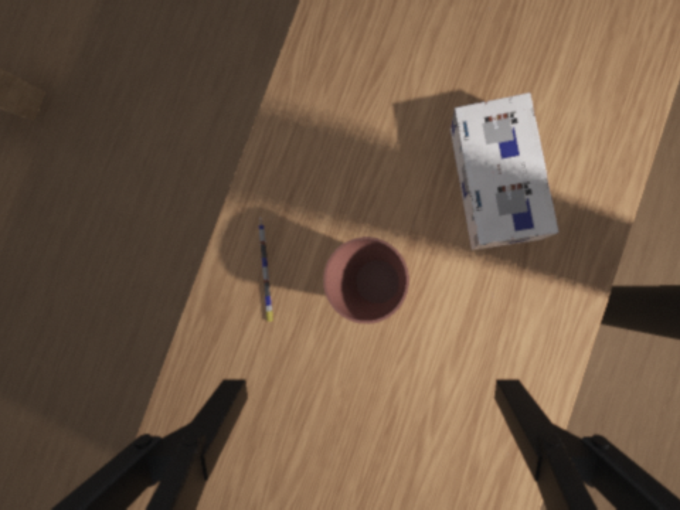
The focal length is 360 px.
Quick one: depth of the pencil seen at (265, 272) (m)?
Approximately 0.497 metres

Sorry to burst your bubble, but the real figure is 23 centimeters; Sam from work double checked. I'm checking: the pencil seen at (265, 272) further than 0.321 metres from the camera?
Nope

